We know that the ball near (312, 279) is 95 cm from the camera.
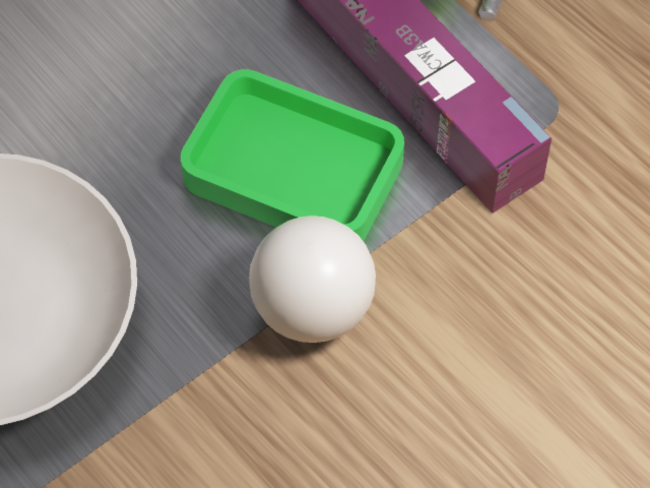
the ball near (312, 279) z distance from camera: 95 cm
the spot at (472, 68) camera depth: 103.9 cm
